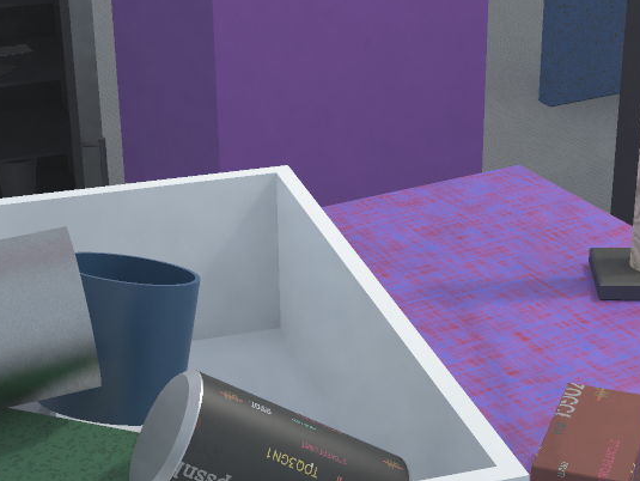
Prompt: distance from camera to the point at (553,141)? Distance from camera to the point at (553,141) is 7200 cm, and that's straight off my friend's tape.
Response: It looks closer to 348 cm, so I'd double-check that 7200 cm.

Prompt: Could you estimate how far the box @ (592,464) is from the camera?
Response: 78.4 cm.

